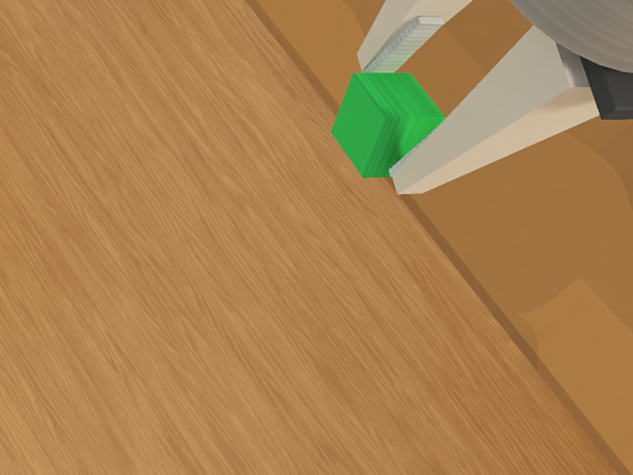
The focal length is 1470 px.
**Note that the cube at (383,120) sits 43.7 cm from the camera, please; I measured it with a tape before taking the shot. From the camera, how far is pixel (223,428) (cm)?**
~159 cm

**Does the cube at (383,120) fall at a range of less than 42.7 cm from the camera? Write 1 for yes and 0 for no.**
0

